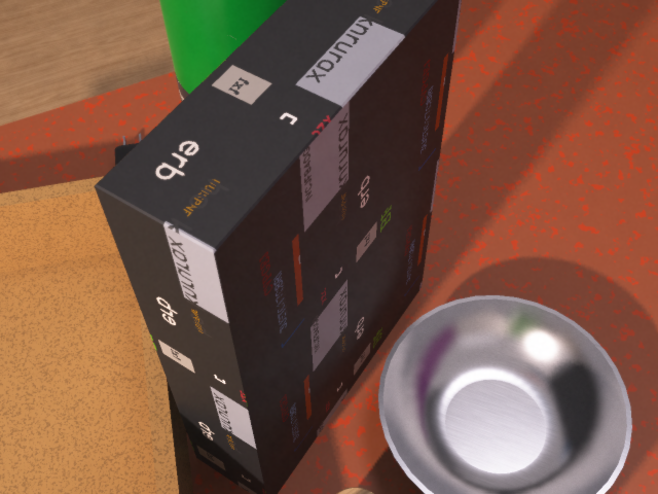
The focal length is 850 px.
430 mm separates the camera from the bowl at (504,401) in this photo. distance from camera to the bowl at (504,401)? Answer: 430 mm
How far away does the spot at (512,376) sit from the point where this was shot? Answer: 438 mm
